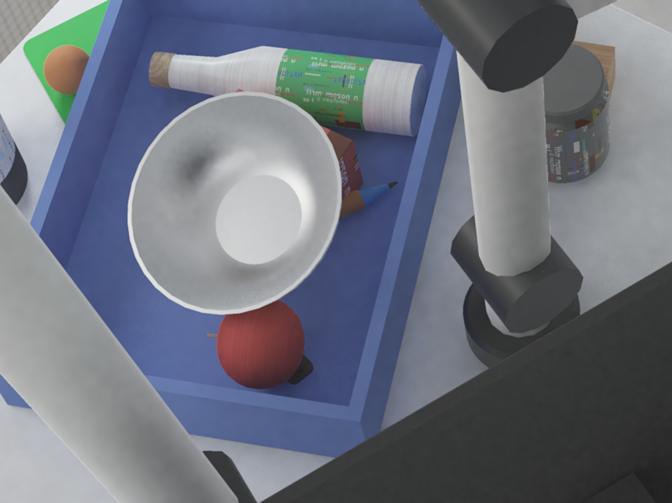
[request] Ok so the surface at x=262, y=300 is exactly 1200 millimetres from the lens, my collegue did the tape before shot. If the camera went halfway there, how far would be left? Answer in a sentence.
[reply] It works out to 600 millimetres.
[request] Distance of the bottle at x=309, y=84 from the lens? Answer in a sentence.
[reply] Seen from the camera, the bottle at x=309, y=84 lies at a depth of 1304 millimetres.
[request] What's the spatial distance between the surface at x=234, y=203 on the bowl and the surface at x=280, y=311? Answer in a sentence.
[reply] A straight line from the surface at x=234, y=203 on the bowl to the surface at x=280, y=311 would be 88 millimetres long.
